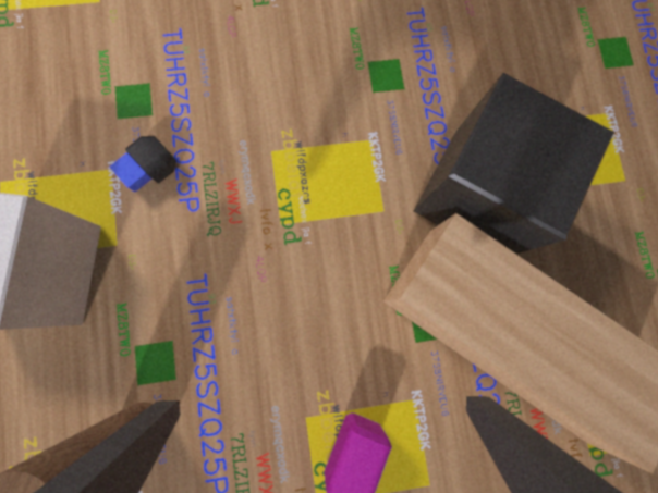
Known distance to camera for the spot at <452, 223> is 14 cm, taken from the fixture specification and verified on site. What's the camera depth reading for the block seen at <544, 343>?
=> The camera is 13.3 cm from the block seen at <544, 343>.
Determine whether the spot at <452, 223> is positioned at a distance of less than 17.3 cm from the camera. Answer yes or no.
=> yes
